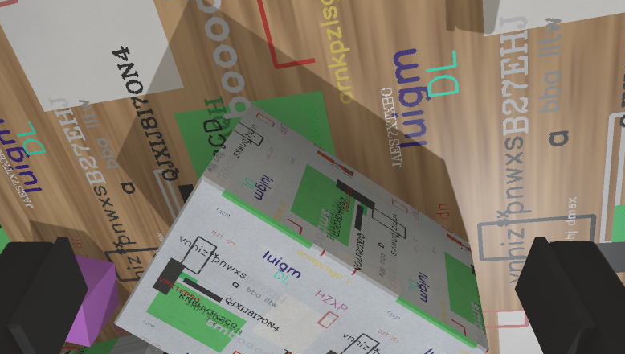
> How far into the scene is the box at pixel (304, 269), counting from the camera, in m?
0.142
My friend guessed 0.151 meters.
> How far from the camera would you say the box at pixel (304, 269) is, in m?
0.142
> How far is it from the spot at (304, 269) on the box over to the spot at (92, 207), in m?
0.121
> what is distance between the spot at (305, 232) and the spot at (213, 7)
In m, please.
0.081
